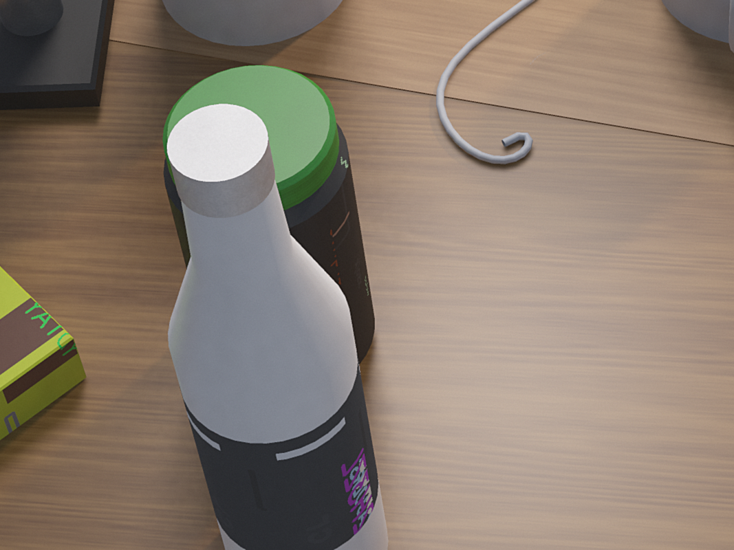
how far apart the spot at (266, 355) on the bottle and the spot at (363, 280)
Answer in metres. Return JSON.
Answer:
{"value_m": 0.159}
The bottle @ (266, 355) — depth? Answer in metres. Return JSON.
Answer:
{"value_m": 0.745}
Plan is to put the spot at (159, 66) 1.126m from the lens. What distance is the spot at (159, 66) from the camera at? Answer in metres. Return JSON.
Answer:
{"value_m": 1.037}
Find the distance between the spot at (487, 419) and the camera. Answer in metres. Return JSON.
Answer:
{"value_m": 0.908}
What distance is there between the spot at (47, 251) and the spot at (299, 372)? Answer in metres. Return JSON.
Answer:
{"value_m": 0.256}
